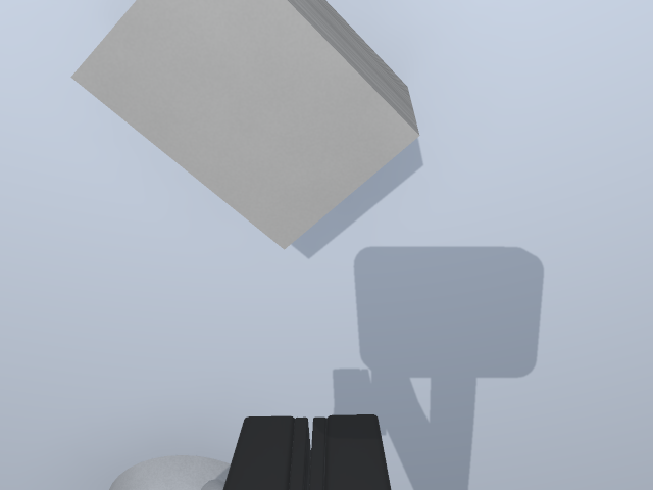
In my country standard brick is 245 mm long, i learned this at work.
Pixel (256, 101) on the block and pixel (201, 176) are 26 mm apart.
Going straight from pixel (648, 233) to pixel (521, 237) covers 43 mm.
